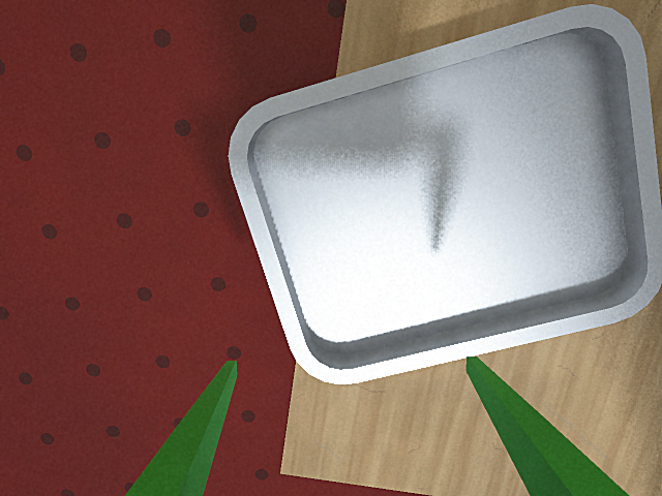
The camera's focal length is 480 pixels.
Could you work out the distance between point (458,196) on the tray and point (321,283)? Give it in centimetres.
7.2
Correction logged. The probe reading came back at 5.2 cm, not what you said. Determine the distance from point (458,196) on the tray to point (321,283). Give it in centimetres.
5.2
